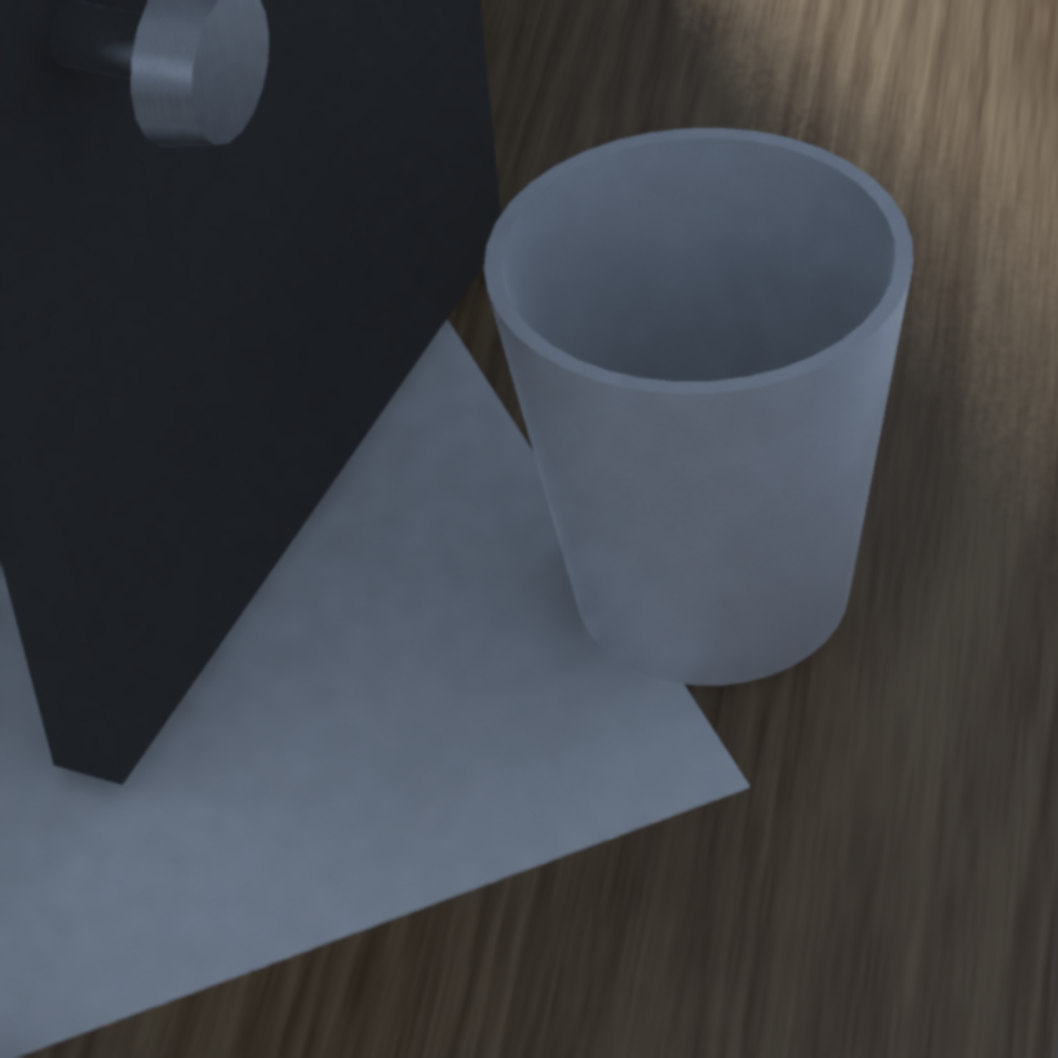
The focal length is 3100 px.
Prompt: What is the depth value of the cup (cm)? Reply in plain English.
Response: Around 51.9 cm.

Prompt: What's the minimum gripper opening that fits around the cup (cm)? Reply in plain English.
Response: That'd be about 6.5 cm.

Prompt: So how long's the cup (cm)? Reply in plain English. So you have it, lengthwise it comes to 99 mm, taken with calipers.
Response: The stated value is 9.9 cm.

